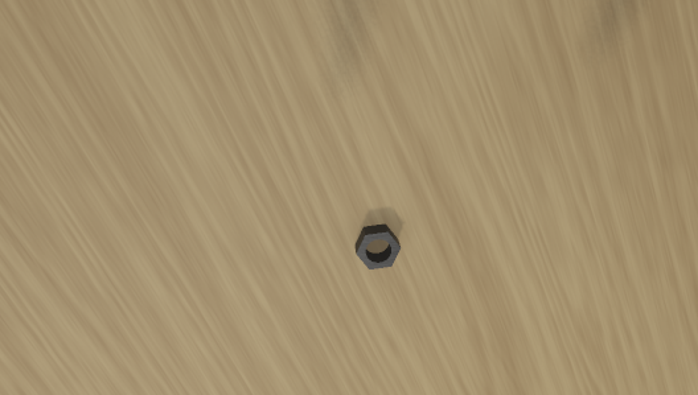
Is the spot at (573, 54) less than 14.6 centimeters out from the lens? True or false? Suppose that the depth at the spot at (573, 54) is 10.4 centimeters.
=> True.
